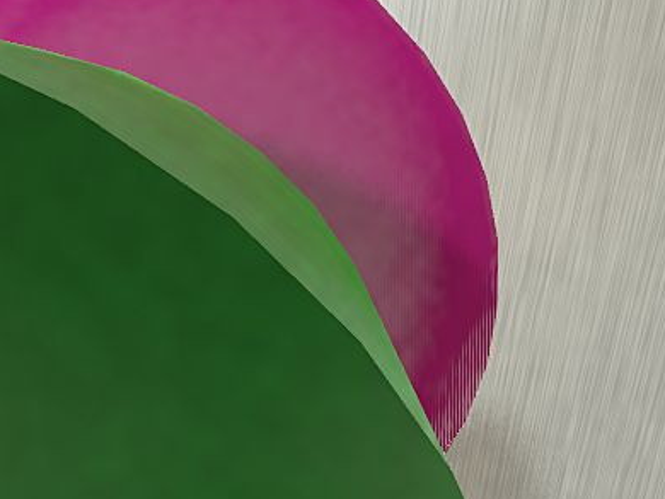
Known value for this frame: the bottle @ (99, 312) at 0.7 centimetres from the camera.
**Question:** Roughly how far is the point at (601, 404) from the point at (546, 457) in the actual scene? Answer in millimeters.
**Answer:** 12 mm

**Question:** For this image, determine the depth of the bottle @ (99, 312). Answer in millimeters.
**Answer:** 7 mm

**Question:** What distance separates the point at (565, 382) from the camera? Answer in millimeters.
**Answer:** 98 mm

